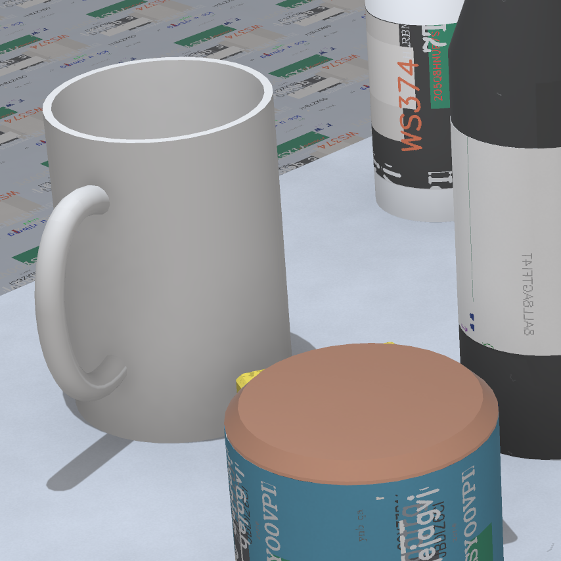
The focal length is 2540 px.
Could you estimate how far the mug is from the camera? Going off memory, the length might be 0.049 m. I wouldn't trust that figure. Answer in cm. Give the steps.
True size ≈ 13.9 cm
Edges: (144, 59), (171, 442)
Apparent size = √((171 - 144)² + (442 - 59)²) = 384 px
Distance = focal length · true size / apparent size = 2540 · 13.9 / 384 = 91.9 cm
